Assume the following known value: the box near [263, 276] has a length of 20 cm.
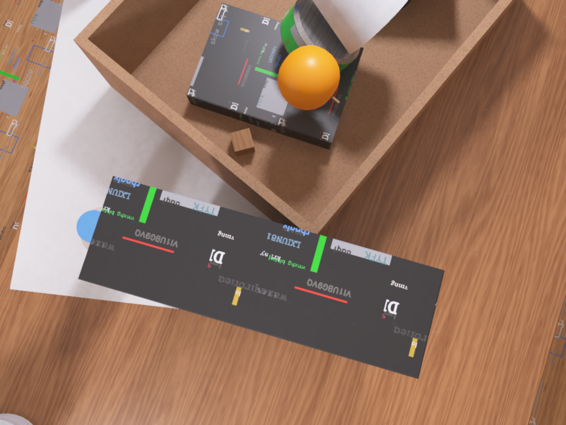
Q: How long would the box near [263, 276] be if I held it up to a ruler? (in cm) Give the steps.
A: Physical size ~ 20.0 cm, as given
Answer: 20.0 cm
